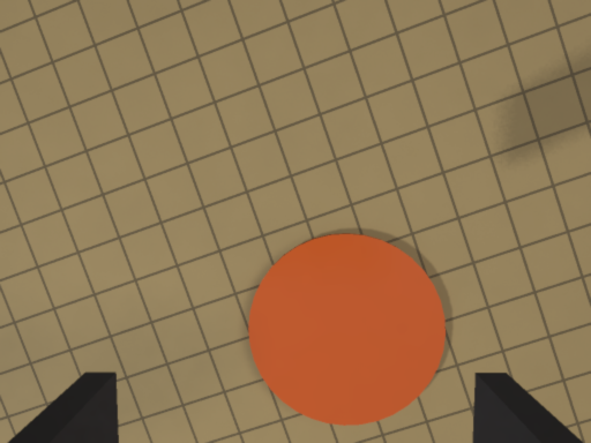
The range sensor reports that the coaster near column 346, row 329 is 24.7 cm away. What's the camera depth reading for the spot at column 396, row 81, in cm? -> The camera depth at the spot at column 396, row 81 is 23.9 cm.
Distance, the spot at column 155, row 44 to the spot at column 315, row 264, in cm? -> The direct distance between the spot at column 155, row 44 and the spot at column 315, row 264 works out to 15.4 cm.
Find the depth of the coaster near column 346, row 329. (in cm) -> The z-distance from the camera to the coaster near column 346, row 329 is 24.7 cm.
